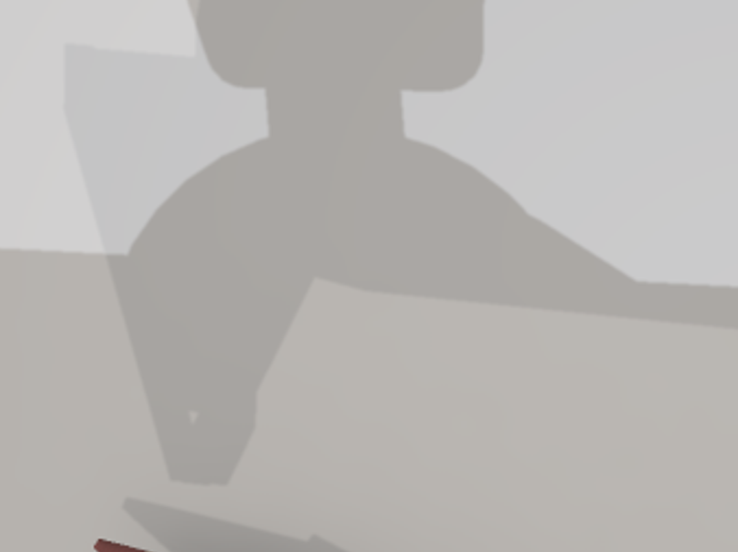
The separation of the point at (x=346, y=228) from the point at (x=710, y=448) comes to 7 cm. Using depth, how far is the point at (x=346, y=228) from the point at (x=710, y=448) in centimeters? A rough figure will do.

7 cm

